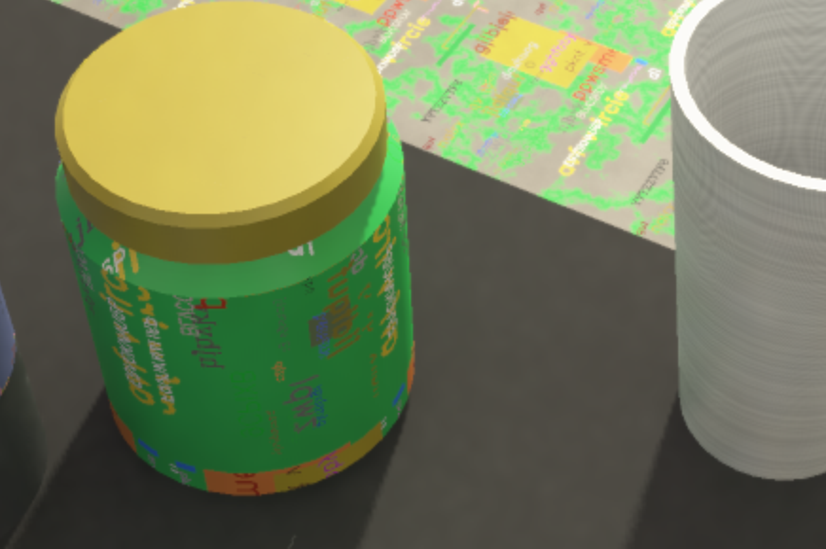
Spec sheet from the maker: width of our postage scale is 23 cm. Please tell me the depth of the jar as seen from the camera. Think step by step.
Real size ~ 7.1 cm
Endpoints: (80, 287), (404, 206)
Size in the image = sqrt((404 - 80)**2 + (287 - 206)**2) = 334 px
Focal length ~ 1770 px
Depth = focal length * real size / size in the image = 1770 * 7.1 / 334 = 37.6 cm
